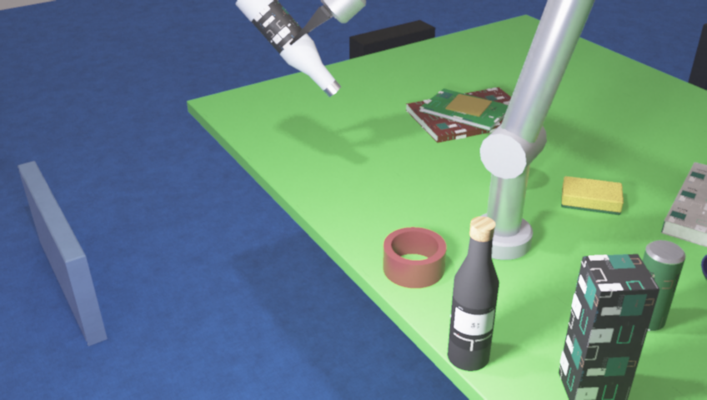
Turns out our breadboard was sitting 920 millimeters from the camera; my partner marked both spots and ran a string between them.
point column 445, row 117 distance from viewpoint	1627 millimeters
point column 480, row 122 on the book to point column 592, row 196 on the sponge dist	334 millimeters
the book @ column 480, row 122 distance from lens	1592 millimeters
